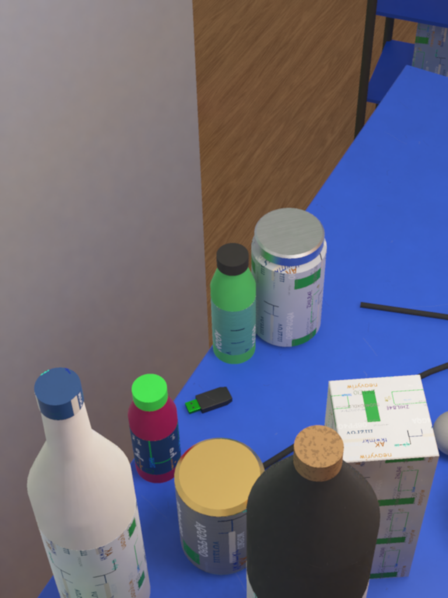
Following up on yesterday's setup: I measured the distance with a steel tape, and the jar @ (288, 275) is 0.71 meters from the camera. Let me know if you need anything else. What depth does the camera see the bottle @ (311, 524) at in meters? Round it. 0.47 meters.
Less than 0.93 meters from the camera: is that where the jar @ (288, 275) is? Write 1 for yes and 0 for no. 1
